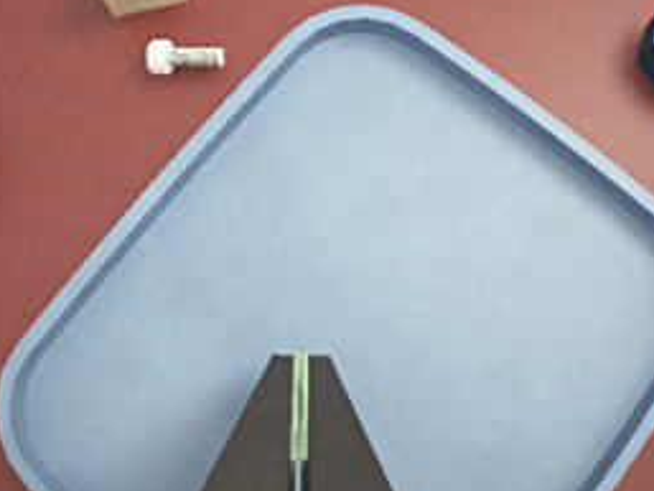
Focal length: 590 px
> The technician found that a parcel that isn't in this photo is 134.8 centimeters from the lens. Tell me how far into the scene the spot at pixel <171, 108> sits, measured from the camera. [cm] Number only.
19
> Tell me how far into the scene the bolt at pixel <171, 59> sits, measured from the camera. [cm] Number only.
18.6
